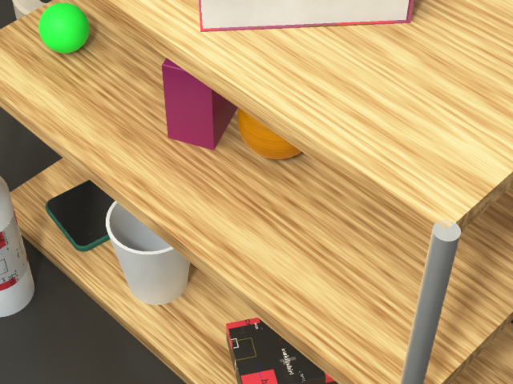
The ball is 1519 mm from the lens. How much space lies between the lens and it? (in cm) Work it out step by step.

Distance ≈ 151.9 cm, as given
Answer: 151.9 cm
